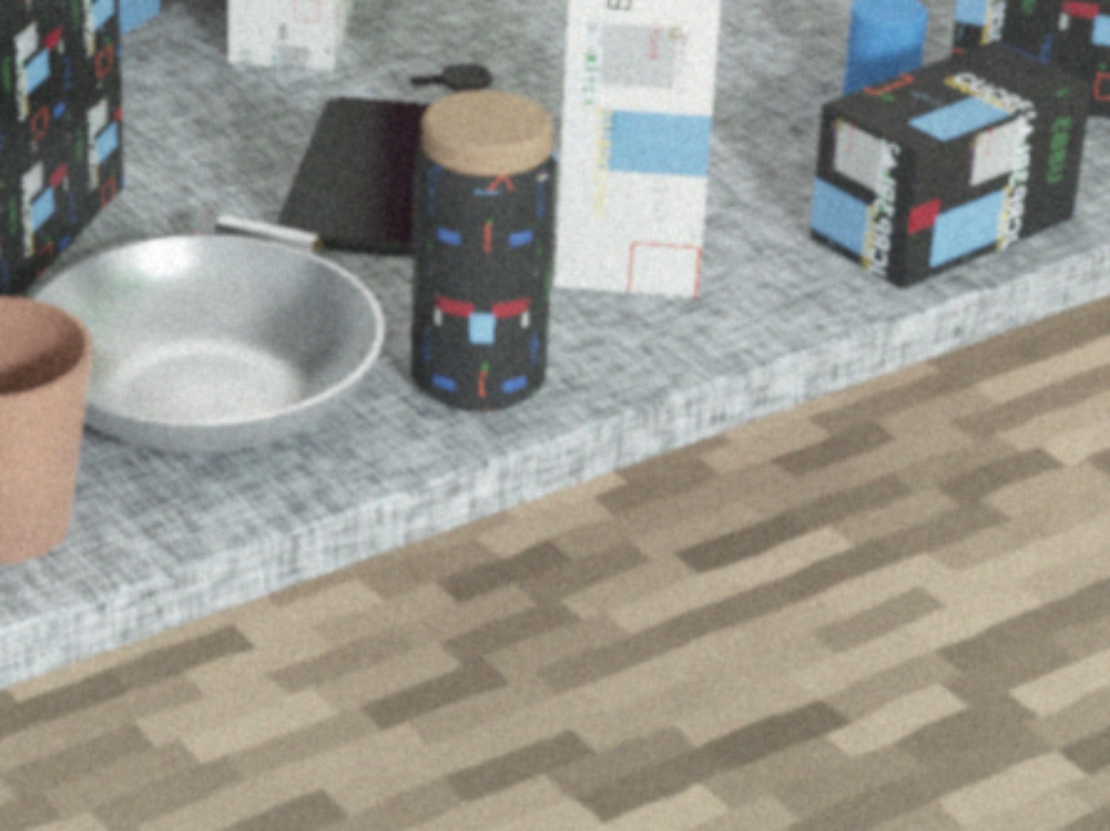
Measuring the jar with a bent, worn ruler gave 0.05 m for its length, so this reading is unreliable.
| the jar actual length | 0.15 m |
